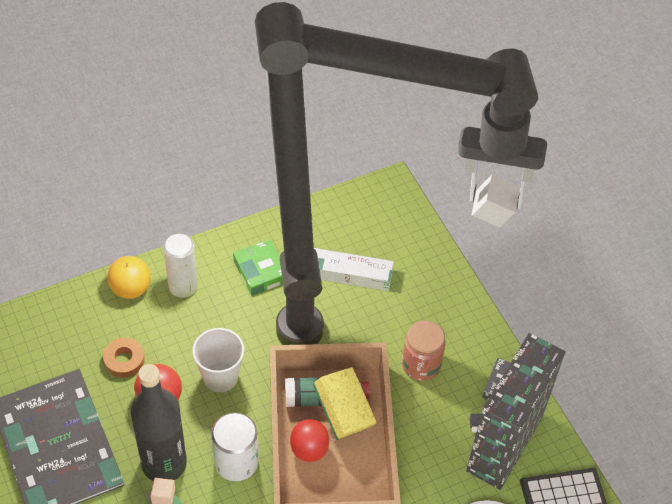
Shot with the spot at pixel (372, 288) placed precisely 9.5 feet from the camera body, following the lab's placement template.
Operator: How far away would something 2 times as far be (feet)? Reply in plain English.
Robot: Going by the figure you gave, it's 19 feet.
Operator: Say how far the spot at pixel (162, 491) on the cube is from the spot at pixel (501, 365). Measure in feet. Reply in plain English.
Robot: 2.6 feet
